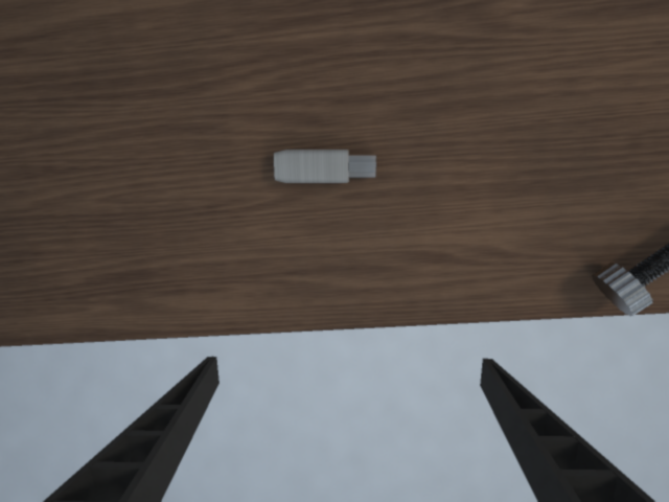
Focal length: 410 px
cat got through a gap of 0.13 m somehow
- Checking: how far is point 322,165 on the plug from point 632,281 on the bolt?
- about 0.175 m
